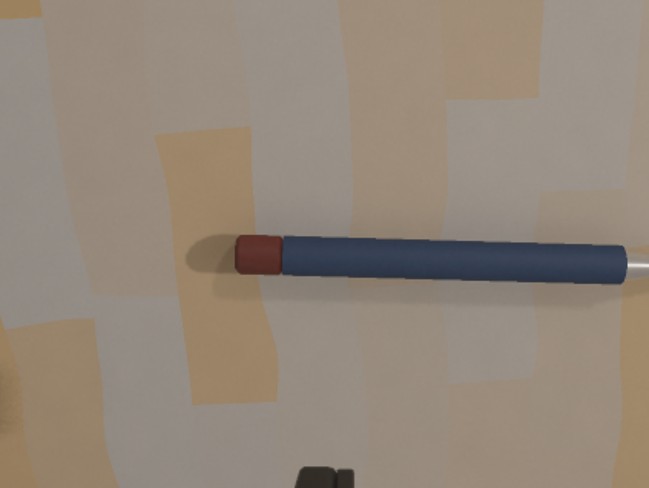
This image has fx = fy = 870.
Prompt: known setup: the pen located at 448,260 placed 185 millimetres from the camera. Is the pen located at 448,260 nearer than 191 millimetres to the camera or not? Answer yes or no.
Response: Yes

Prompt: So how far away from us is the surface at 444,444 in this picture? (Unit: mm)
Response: About 210 millimetres

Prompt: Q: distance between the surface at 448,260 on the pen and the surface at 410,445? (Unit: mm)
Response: About 53 millimetres

